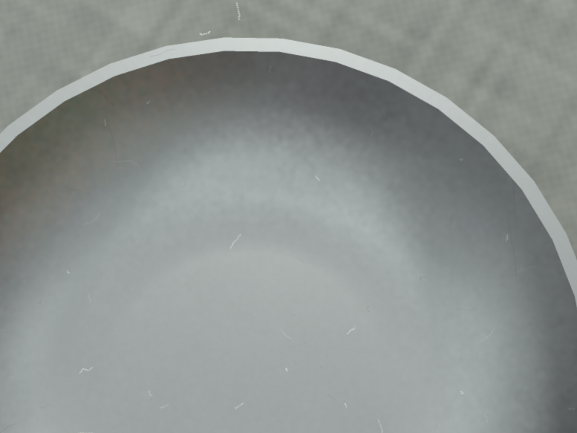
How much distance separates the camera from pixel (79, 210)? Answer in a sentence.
Relative to the camera, pixel (79, 210) sits at a depth of 27 cm.
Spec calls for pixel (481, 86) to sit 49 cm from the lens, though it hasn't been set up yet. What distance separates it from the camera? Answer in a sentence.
The range from the camera to pixel (481, 86) is 28 cm.
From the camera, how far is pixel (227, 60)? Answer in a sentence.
Measured from the camera, pixel (227, 60) is 26 cm away.
